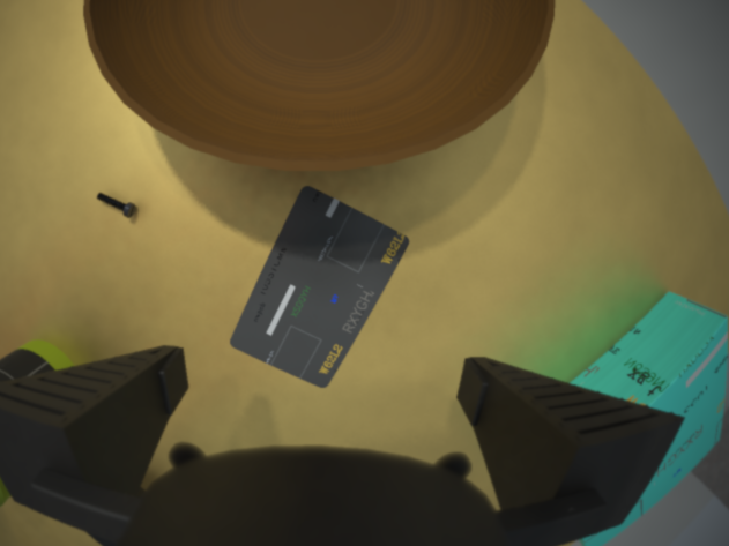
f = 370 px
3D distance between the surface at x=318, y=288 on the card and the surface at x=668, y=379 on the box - 194 mm.
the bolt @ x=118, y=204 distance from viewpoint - 142 mm.
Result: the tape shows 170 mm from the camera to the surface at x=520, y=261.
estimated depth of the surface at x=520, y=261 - 170 mm.
